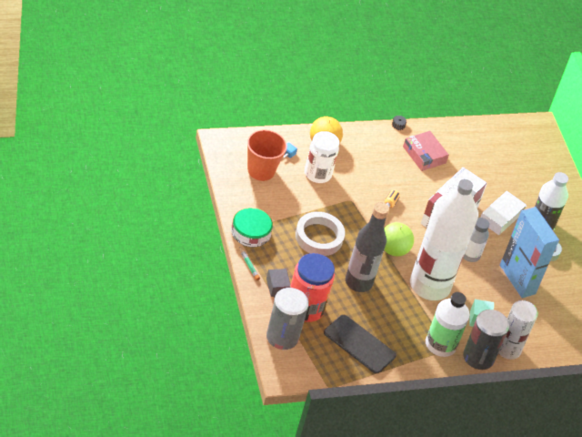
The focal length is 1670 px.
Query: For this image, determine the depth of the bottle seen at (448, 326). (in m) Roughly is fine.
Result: about 3.3 m
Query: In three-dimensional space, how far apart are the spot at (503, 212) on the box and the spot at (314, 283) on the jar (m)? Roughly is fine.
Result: about 0.6 m
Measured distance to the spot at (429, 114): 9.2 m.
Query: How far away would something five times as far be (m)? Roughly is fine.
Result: 46 m
